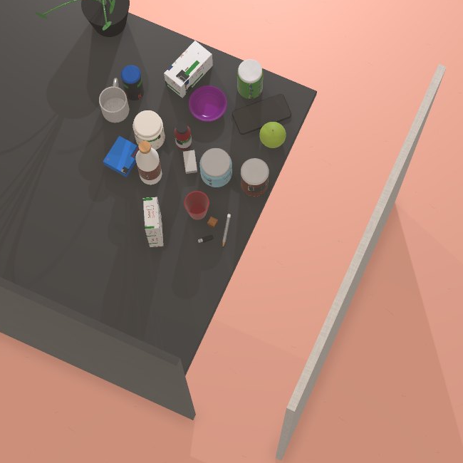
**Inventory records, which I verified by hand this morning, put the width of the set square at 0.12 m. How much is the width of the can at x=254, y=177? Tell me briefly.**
The span of the can at x=254, y=177 from edge to edge is 0.07 m.

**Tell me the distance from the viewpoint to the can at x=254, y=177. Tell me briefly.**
Seen from the camera, the can at x=254, y=177 lies at a depth of 3.45 m.

